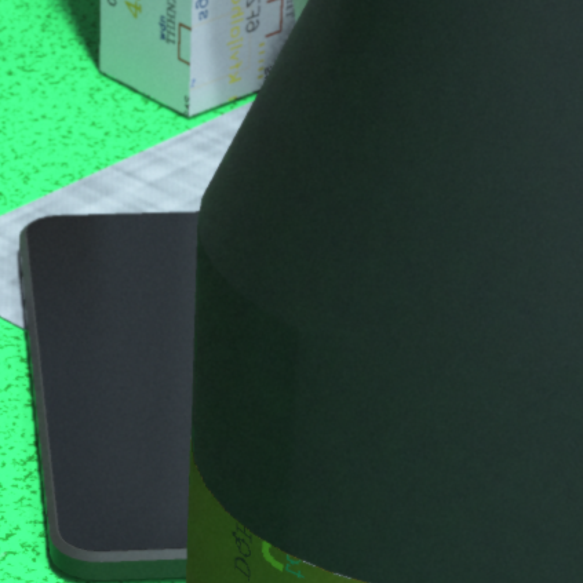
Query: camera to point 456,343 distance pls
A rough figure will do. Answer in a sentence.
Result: Its depth is about 36 centimeters.
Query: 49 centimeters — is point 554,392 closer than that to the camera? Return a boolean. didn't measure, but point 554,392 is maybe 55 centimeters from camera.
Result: true
